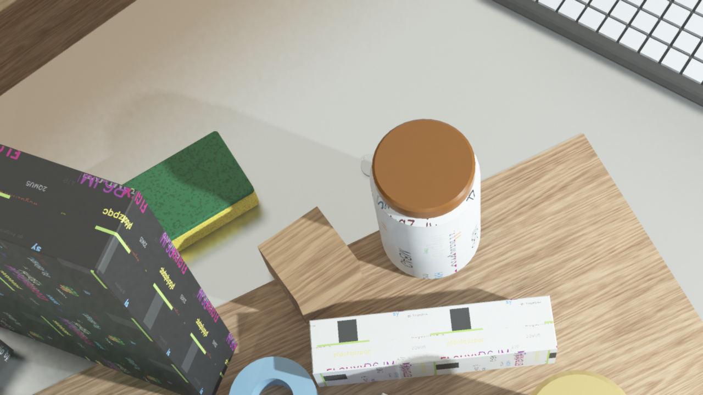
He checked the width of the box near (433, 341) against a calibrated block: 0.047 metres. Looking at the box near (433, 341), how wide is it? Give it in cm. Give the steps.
Actual size = 4.7 cm (given)
So the width is 4.7 cm.
